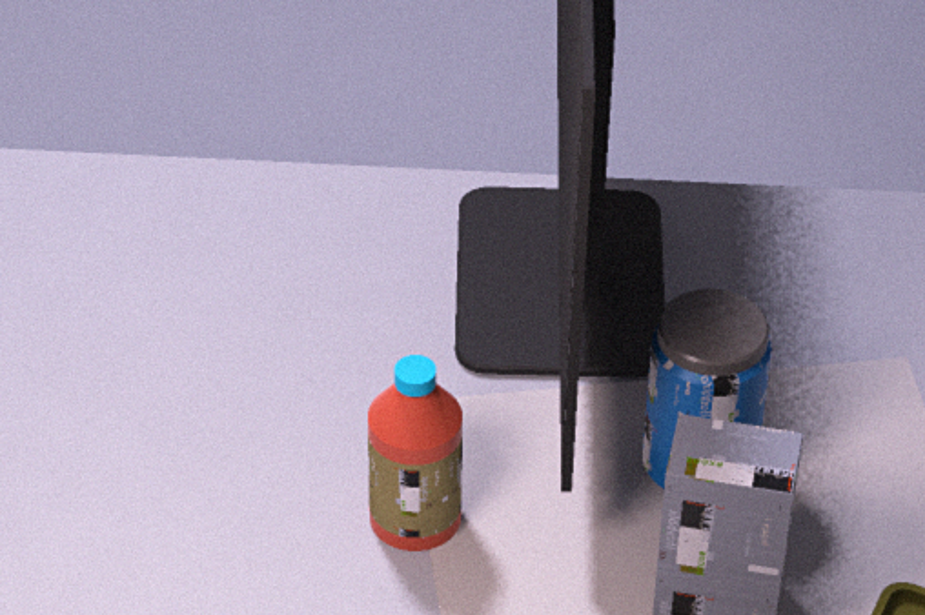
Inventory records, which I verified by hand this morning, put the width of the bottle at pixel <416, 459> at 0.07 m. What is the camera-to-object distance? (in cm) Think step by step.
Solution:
Real size = 7.0 cm (as stated)
Edge pixels: (368, 453), (461, 453)
Apparent size = 461 - 368 = 93 px
Focal length ≈ 2800 px
Depth = focal length * real size / apparent size = 2800 * 7.0 / 93 = 210.8 cm
